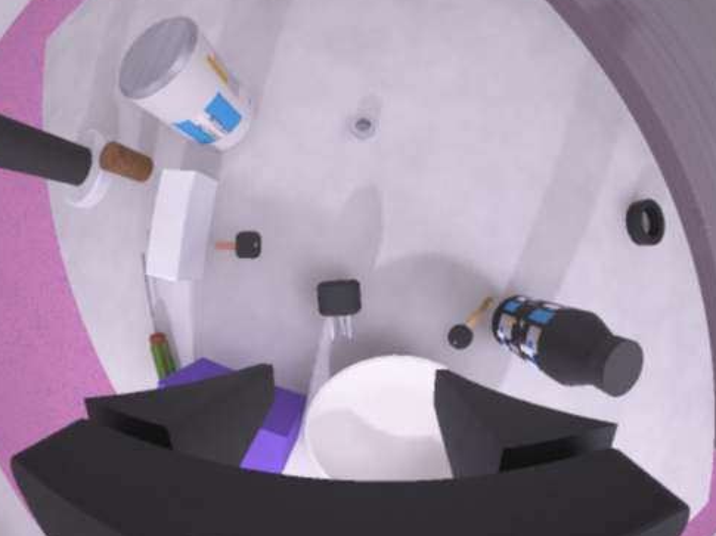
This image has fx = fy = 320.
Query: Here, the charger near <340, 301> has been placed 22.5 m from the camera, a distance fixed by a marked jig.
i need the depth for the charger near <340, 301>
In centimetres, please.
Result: About 22.5cm, going by the photo. Is 22.5 m a typo?
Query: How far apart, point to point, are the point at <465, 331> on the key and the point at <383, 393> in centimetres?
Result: Around 8.7cm
